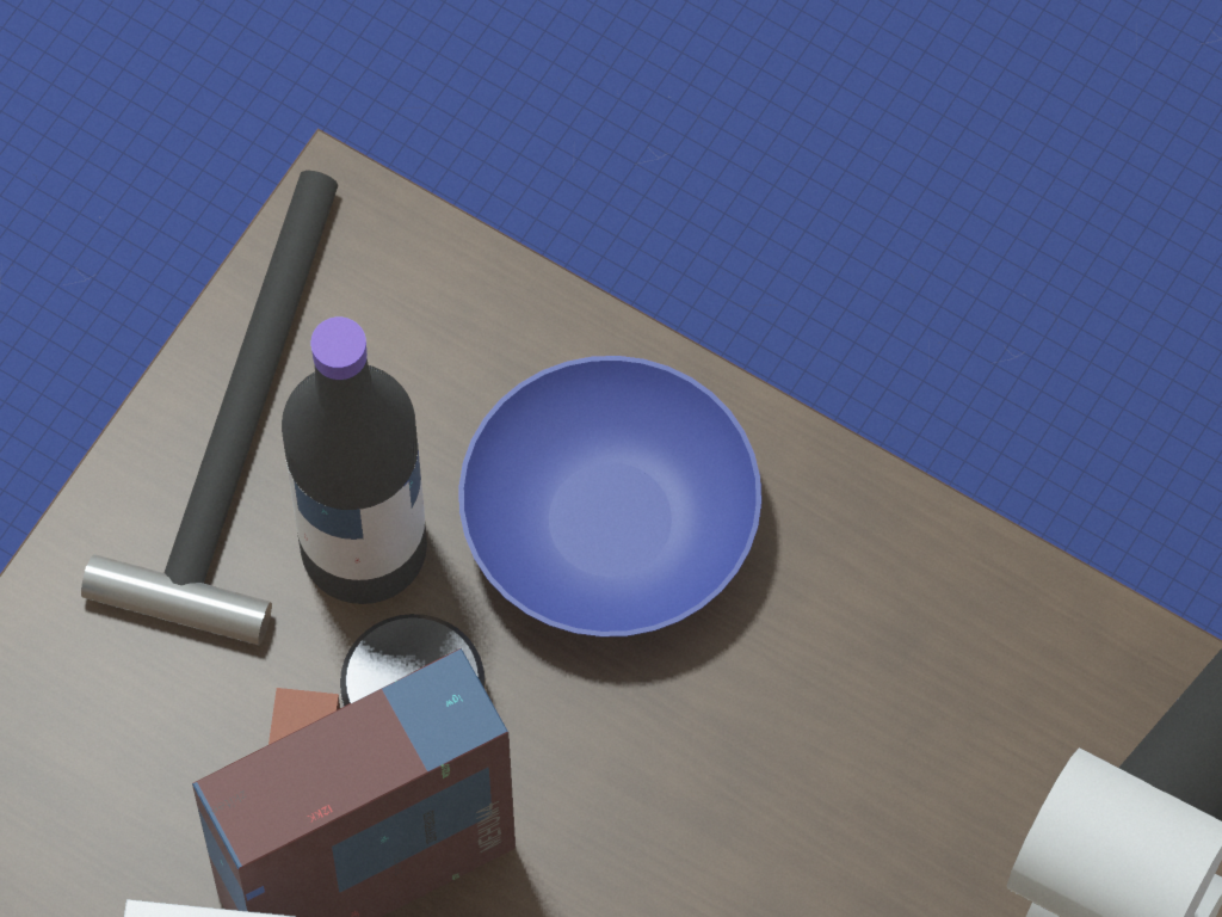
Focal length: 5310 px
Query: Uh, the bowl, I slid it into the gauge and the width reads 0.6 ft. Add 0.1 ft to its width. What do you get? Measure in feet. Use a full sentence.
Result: That comes to 0.7 ft.
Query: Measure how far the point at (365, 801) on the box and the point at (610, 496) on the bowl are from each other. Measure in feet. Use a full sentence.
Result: As the crow flies, the point at (365, 801) on the box to the point at (610, 496) on the bowl is 1.2 ft.
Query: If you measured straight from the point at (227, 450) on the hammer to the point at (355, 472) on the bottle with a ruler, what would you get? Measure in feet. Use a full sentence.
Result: The Euclidean distance from the point at (227, 450) on the hammer to the point at (355, 472) on the bottle measures 0.7 ft.
